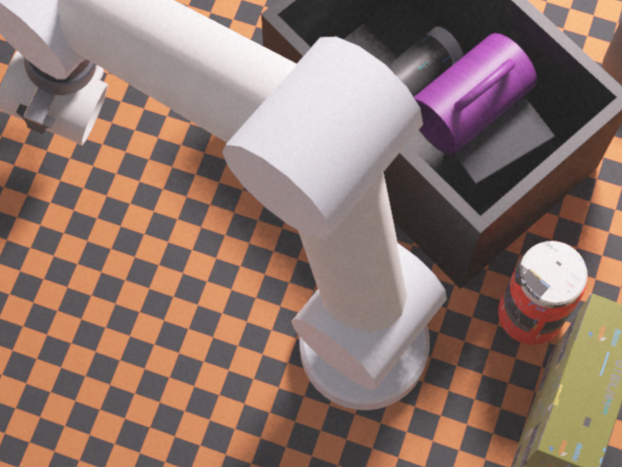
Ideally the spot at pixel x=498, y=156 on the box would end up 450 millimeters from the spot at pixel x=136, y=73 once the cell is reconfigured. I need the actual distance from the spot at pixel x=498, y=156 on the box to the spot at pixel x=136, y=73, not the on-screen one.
436 millimeters
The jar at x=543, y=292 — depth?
1224 millimeters
